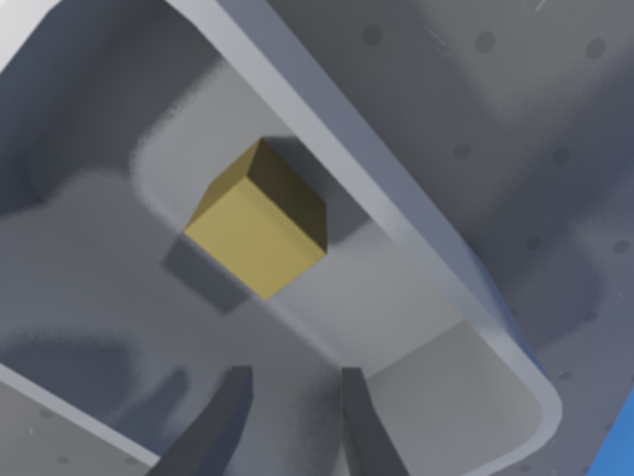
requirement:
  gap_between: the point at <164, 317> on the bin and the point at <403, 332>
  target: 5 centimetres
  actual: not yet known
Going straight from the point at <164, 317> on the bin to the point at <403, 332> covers 13 centimetres.
